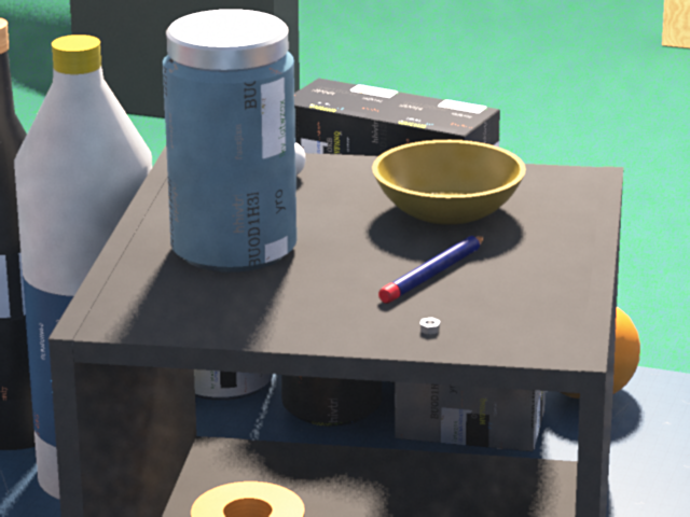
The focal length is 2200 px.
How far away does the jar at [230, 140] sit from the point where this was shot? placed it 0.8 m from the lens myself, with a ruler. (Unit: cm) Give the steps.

Distance from the camera ≈ 80.0 cm, as given
There's nothing to calculate: the depth is 80.0 cm.
